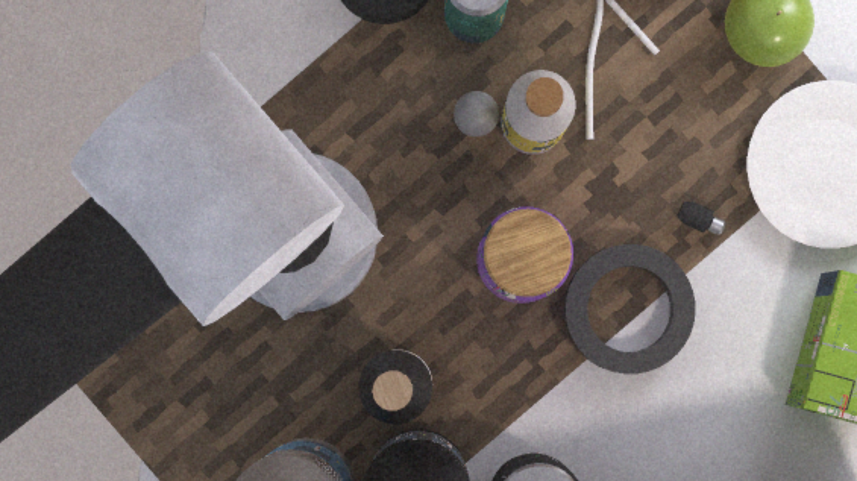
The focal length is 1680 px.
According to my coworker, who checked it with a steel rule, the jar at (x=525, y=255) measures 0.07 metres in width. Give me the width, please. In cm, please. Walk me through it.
Physical size ≈ 7.0 cm (as stated)
So the width is 7.0 cm.
